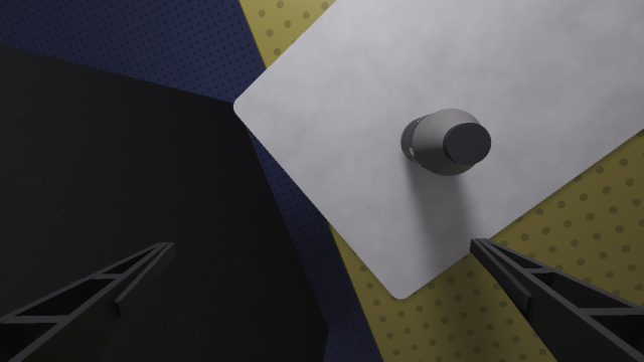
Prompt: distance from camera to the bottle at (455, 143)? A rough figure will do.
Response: 23 cm

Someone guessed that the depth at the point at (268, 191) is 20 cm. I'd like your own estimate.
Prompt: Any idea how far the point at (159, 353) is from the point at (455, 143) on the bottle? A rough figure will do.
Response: 57 cm

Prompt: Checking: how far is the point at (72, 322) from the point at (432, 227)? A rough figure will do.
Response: 40 cm

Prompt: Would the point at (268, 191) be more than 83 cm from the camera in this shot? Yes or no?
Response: yes

